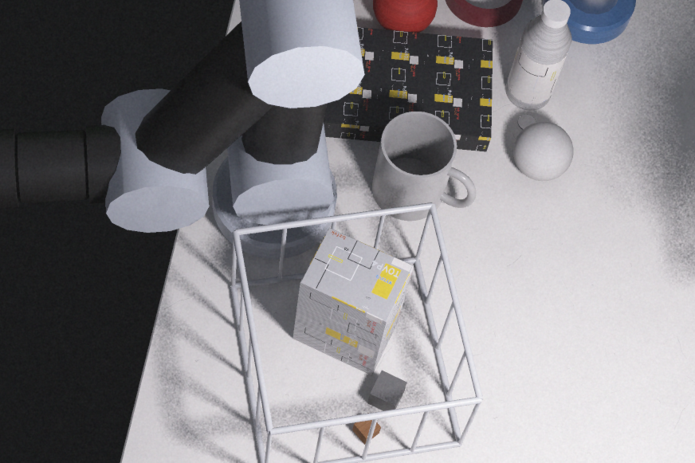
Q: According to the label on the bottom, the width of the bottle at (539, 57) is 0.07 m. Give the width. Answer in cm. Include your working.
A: True span = 7.0 cm (your figure)
No estimate is needed, so the answer is 7.0 cm.
